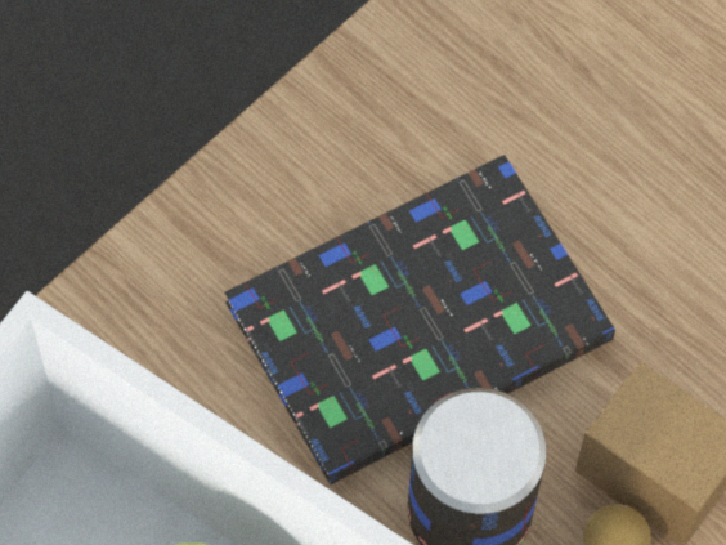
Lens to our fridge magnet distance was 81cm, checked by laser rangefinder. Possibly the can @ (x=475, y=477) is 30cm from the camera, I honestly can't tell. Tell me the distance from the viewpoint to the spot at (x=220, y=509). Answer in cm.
144

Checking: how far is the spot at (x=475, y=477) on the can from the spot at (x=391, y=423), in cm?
12

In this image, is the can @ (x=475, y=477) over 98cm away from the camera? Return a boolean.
true

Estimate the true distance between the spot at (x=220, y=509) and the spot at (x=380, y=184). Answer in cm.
26

